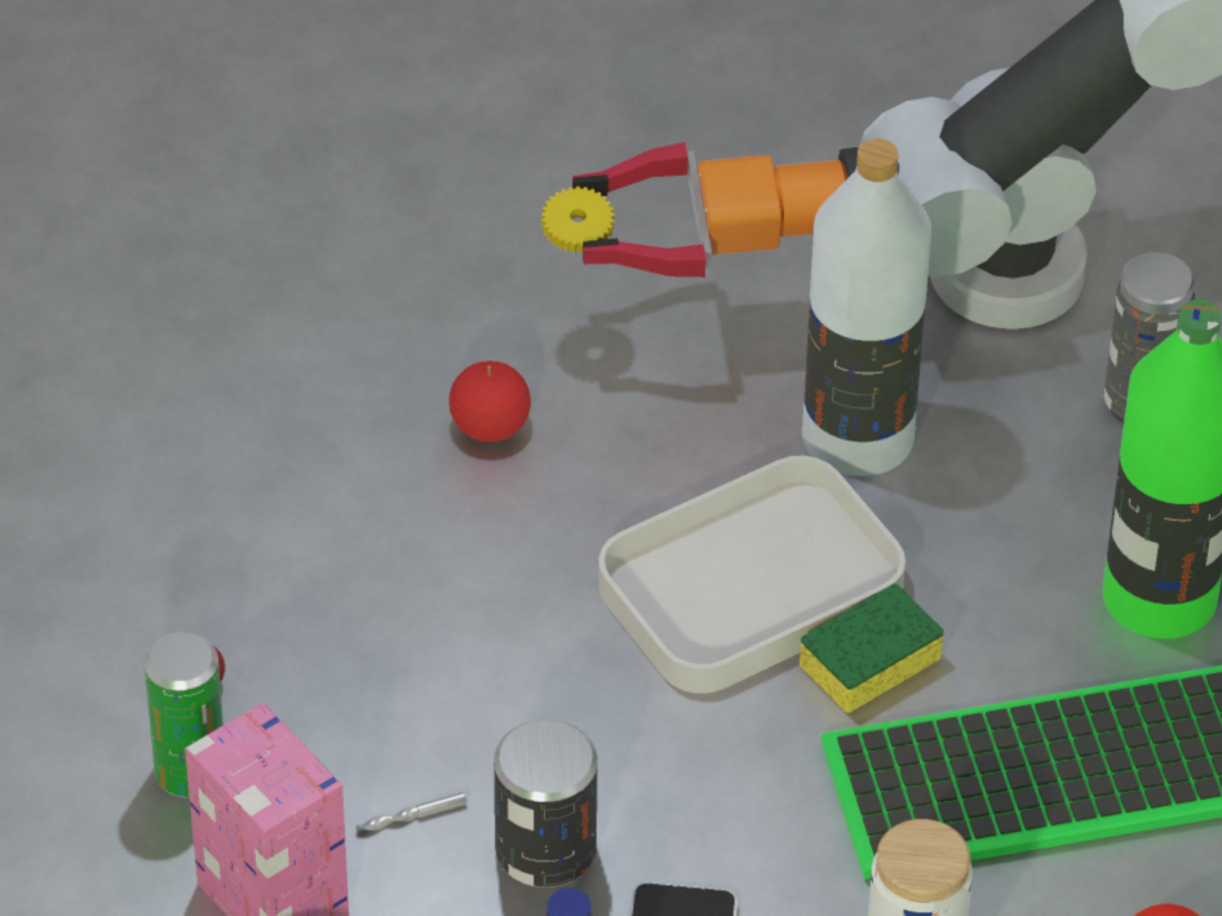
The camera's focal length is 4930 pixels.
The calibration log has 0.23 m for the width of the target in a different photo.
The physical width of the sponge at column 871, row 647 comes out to 0.07 m.
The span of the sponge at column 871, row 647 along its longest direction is 0.1 m.
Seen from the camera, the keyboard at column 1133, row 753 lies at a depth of 3.63 m.
